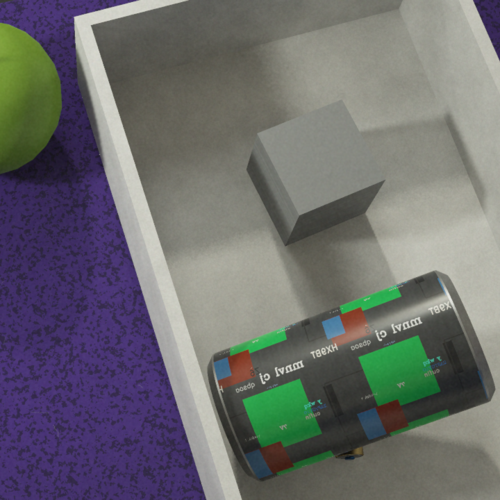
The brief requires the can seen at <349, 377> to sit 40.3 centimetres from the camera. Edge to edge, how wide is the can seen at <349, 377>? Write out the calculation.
Depth ≈ 53.8 cm
Edges: (323, 311), (372, 442)
Size in the image = √((372 - 323)² + (442 - 311)²) = 140 px
Focal length ≈ 1150 px
Physical size = depth · size in the image / focal length = 53.8 · 140 / 1150 = 6.5 cm
